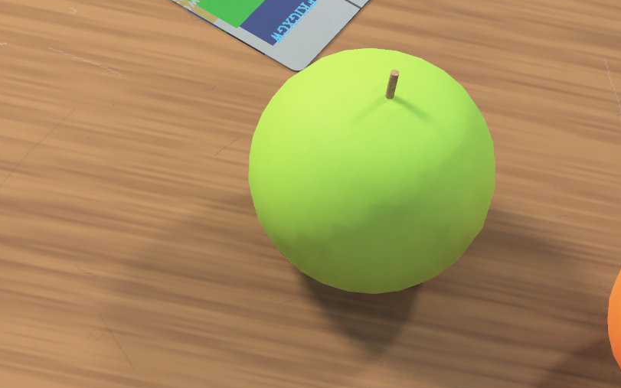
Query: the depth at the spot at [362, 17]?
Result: 0.99m
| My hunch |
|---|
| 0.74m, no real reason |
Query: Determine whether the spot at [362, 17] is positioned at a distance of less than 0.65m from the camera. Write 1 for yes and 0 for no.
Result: 0
